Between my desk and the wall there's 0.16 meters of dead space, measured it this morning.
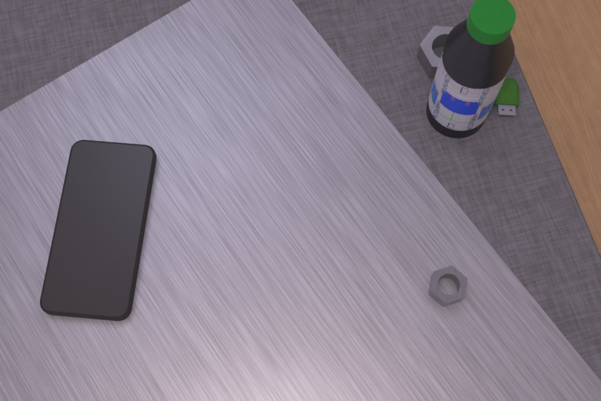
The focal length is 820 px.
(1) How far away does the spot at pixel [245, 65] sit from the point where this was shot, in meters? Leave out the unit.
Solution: 0.69
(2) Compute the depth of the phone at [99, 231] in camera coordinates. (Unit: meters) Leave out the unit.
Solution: 0.633
